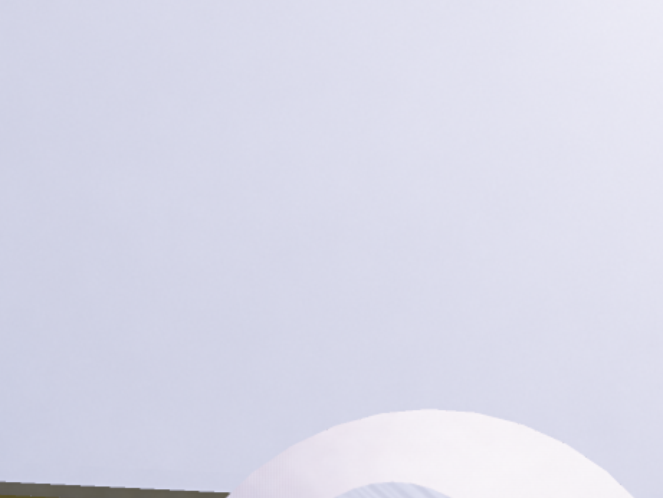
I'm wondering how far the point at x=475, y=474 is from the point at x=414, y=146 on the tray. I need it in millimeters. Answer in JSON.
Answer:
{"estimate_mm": 296}
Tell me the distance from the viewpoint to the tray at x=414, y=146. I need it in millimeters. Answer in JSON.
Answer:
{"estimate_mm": 740}
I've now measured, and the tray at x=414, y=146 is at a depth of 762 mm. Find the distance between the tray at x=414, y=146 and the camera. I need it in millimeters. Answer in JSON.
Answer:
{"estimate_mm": 762}
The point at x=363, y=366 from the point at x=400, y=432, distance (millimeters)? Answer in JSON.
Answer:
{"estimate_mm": 261}
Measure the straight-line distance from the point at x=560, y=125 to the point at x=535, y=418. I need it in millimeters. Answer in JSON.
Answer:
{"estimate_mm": 76}
